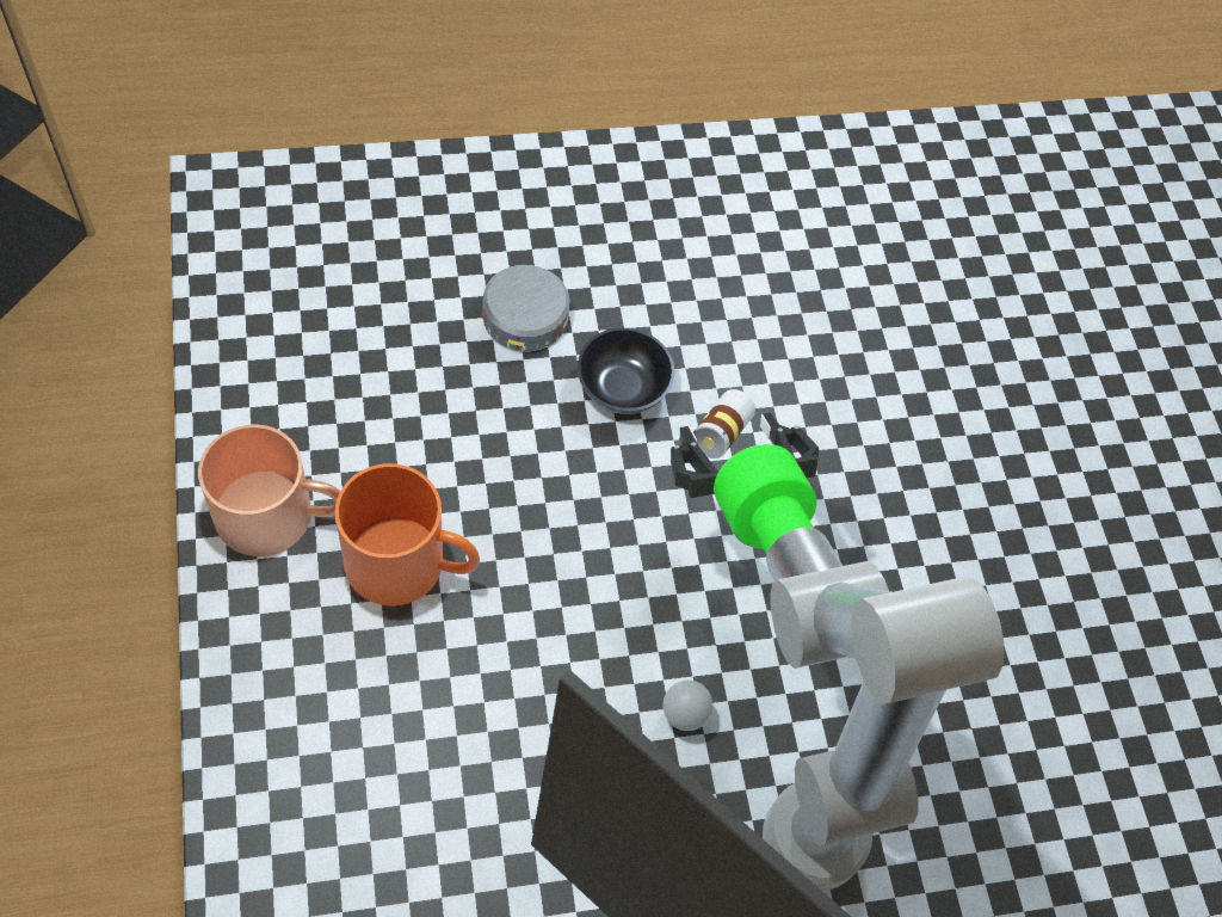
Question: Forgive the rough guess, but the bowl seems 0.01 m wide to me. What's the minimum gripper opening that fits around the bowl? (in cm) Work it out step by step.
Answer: Distance ~ 138.2 cm
Edge pixels: (593, 337), (658, 402)
Size in pixels = sqrt((658 - 593)**2 + (402 - 337)**2) = 92 px
Focal length ~ 1420 px
Physical size = distance * size in pixels / focal length = 138.2 * 92 / 1420 = 9.0 cm
